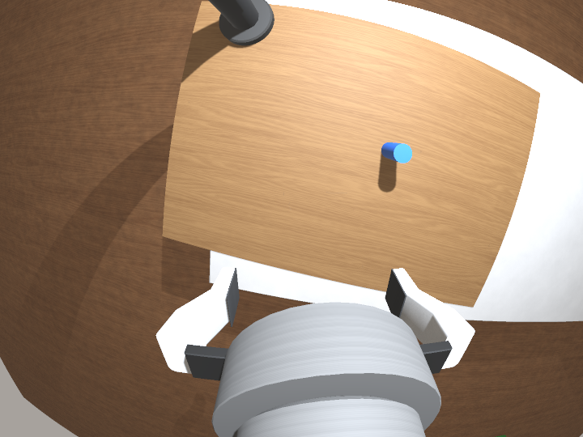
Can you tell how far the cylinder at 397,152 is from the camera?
roughly 35.1 cm
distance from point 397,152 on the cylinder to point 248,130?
roughly 23.7 cm
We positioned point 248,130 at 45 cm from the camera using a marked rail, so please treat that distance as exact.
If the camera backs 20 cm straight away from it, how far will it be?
65 cm
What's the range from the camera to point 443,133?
roughly 41.3 cm
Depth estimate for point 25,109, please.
roughly 127.4 cm
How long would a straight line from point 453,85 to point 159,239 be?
roughly 143 cm
